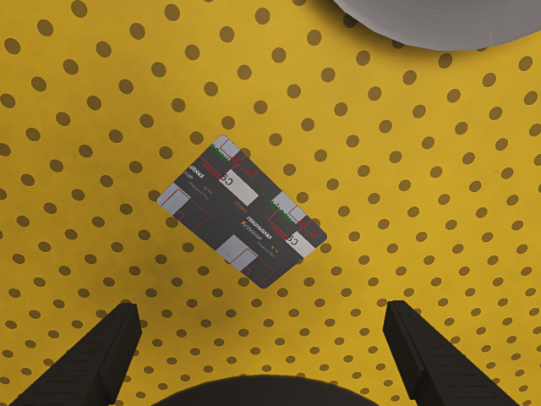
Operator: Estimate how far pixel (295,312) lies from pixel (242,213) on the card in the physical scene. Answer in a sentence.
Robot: It's about 7.9 centimeters.
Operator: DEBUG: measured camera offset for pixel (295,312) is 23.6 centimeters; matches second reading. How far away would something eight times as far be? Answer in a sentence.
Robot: It works out to 188.8 centimeters.
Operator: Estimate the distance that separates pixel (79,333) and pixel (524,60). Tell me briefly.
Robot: Straight line: 29.8 centimeters.
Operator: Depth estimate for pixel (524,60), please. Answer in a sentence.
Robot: That's 17.9 centimeters.
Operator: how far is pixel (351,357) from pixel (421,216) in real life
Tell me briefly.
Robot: Straight line: 11.4 centimeters.
